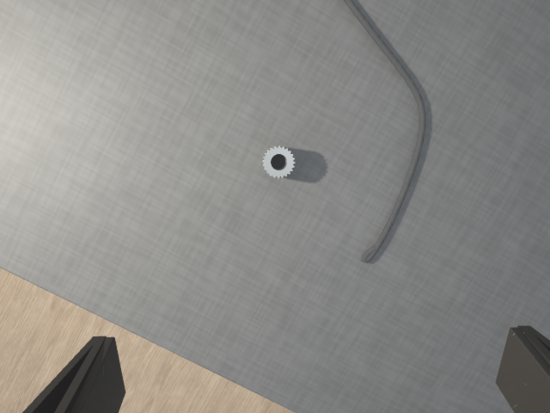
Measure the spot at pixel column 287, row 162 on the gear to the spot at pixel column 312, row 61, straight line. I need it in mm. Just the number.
88

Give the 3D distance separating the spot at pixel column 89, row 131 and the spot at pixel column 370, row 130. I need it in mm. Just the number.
236

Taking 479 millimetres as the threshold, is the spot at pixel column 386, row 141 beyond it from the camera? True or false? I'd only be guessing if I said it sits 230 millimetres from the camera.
false

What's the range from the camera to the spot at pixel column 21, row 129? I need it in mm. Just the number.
359

